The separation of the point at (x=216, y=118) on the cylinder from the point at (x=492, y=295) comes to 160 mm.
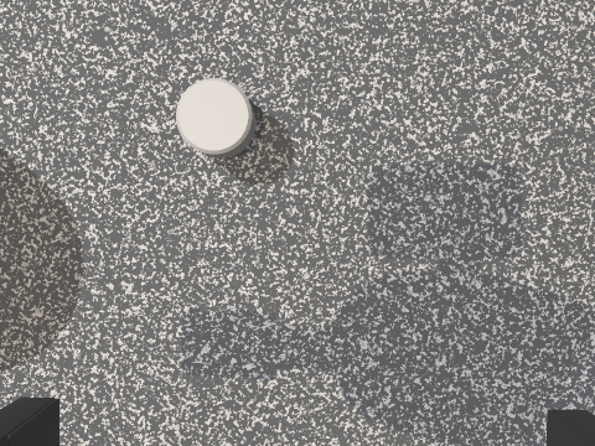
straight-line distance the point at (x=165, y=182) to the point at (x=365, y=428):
158 mm
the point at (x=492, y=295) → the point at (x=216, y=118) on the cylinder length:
160 mm
